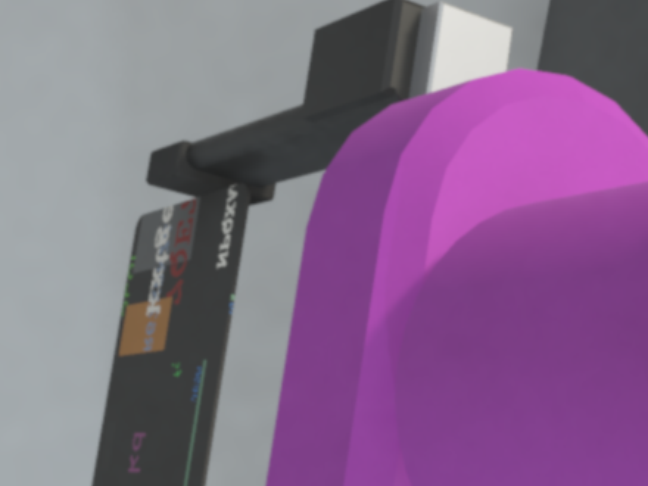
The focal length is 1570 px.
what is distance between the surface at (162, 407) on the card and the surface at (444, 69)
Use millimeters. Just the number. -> 107
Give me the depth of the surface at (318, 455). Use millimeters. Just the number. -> 204
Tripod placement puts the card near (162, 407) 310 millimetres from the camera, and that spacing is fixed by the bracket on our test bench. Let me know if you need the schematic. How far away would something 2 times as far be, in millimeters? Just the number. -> 620
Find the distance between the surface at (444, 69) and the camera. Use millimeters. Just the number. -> 238
